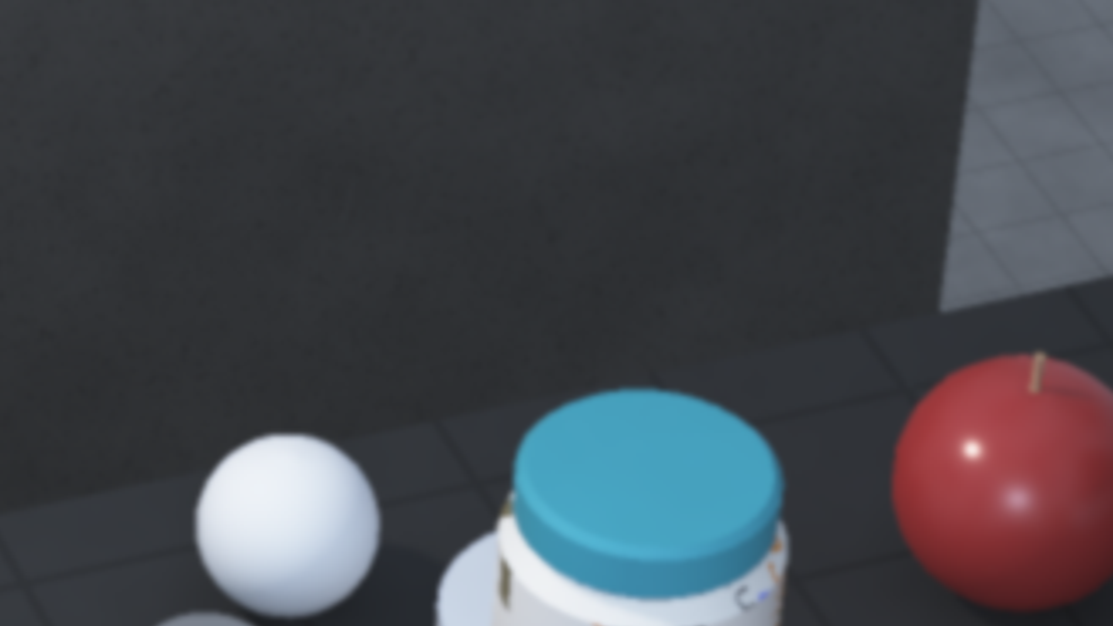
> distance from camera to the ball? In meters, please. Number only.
1.64
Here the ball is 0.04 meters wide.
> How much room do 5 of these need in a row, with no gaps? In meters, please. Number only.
0.2
